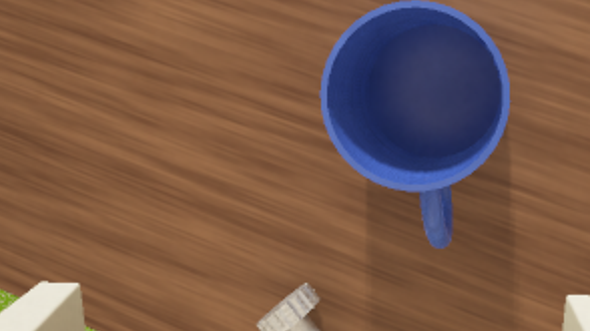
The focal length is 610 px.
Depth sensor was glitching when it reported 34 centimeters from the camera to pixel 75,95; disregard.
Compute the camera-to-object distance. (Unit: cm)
roughly 42.4 centimeters

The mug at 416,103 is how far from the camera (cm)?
roughly 34.8 centimeters

